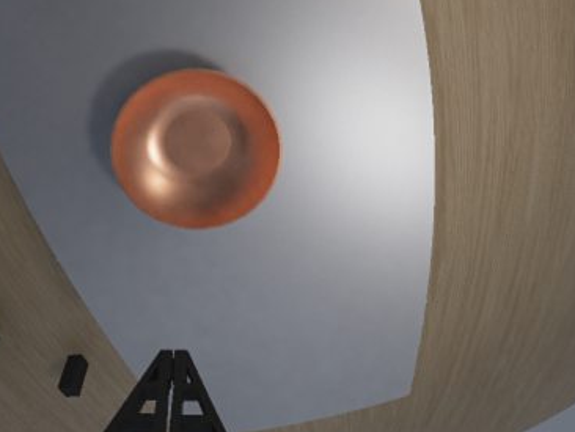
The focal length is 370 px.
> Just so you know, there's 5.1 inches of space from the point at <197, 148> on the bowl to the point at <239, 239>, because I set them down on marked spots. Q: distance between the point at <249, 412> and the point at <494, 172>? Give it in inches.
It comes to 56.3 inches.
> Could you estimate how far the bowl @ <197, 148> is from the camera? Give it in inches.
The depth is 15.1 inches.
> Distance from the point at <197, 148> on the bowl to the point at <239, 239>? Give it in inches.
Based on your figure, 5.1 inches.
